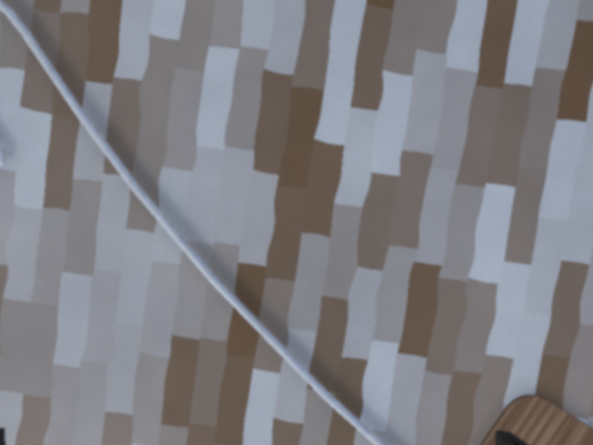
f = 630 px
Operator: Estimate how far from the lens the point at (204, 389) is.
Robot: 234 millimetres.
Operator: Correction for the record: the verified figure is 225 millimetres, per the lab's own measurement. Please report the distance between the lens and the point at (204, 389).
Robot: 225 millimetres.
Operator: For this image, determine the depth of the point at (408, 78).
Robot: 210 millimetres.
